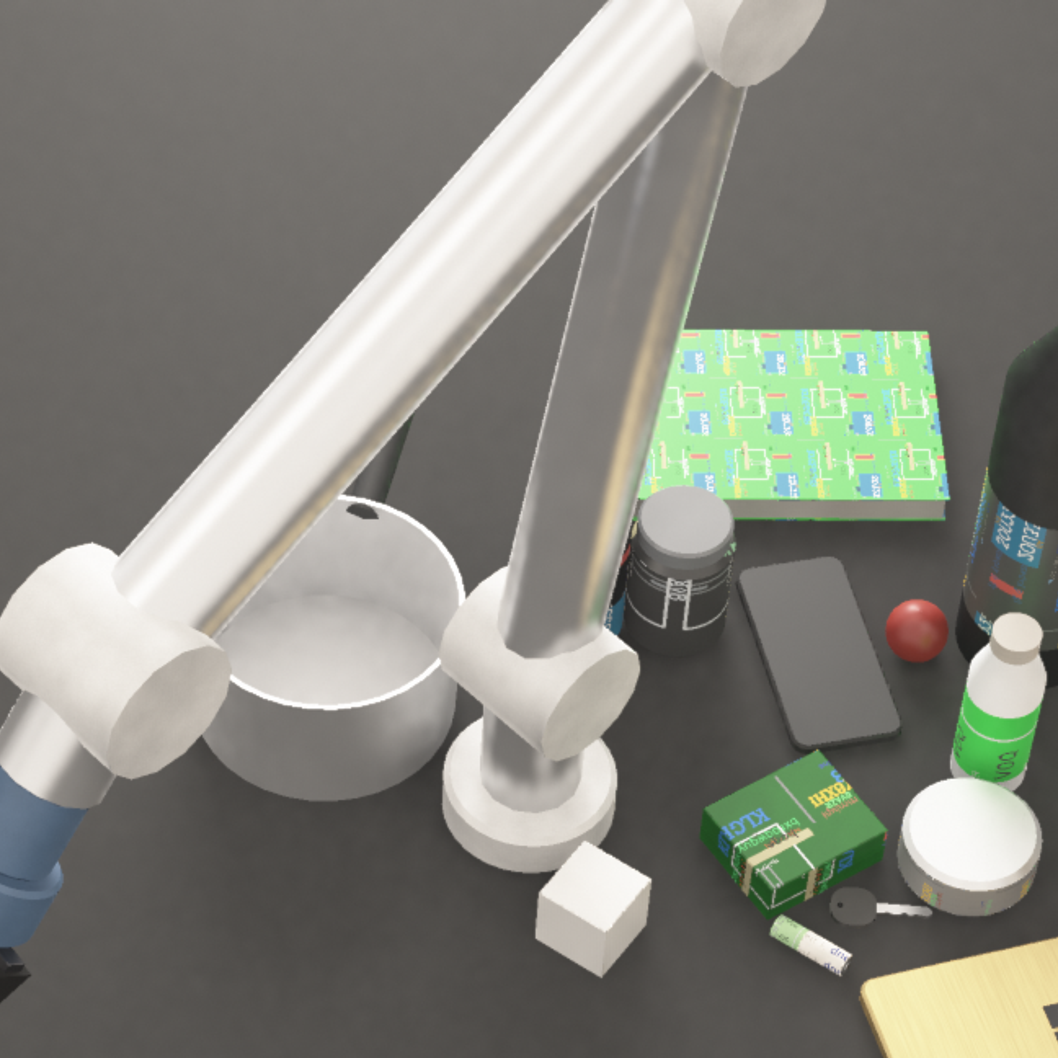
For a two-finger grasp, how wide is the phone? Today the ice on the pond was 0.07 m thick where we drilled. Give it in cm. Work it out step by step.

Depth: about 258.8 cm
Opposite edges: (766, 673), (870, 636)
Span in pixels = sqrt((870 - 766)^2 + (673 - 636)^2) = 110 px
Focal length: about 4080 px
Physical span = depth * span in pixels / focal length = 258.8 * 110 / 4080 = 7.0 cm
